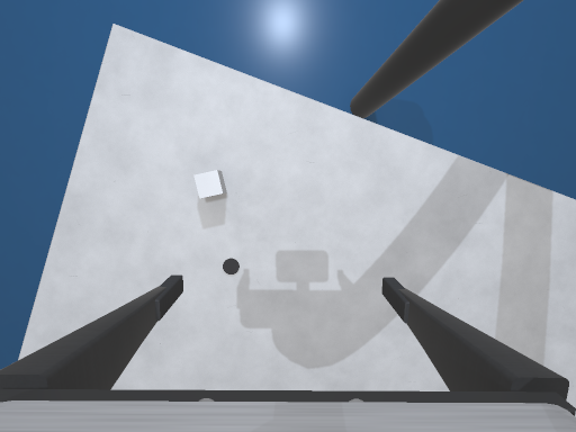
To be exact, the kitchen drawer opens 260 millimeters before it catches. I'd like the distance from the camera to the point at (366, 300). ~422 millimeters
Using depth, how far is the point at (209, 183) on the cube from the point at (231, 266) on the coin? ~119 millimeters
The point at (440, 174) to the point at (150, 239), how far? ~414 millimeters
